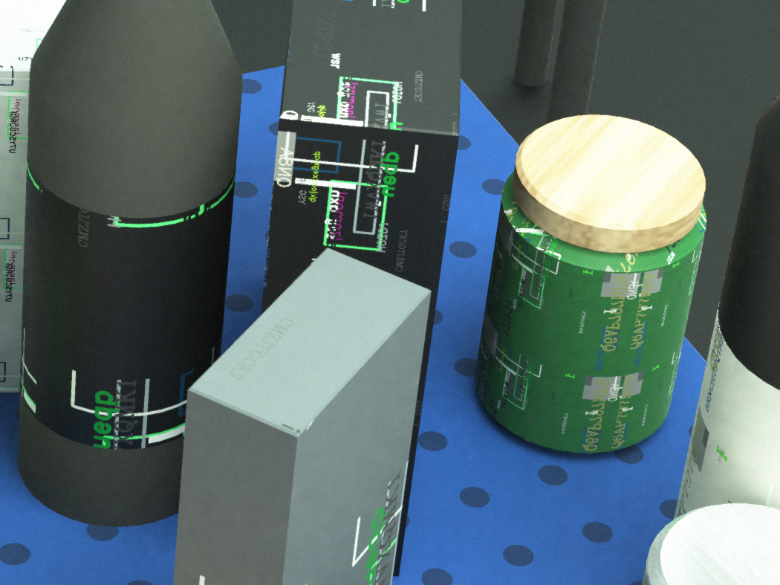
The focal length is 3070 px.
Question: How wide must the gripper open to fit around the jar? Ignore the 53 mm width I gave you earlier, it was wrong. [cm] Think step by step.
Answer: Depth ≈ 122.4 cm
Edge pixels: (491, 269), (691, 299)
Span in pixels = √((691 − 491)² + (299 − 269)²) = 202 px
Actual span = depth × span in pixels / focal length = 122.4 × 202 / 3070 = 8.1 cm
